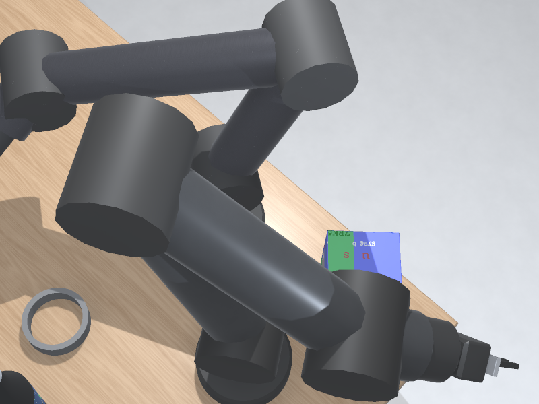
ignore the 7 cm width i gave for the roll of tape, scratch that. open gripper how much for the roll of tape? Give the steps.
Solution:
Depth ≈ 117.8 cm
Opposite edges: (25, 337), (86, 306)
Apparent size = √((86 - 25)² + (337 - 306)²) = 68 px
Focal length ≈ 850 px
Physical size = depth · apparent size / focal length = 117.8 · 68 / 850 = 9.4 cm
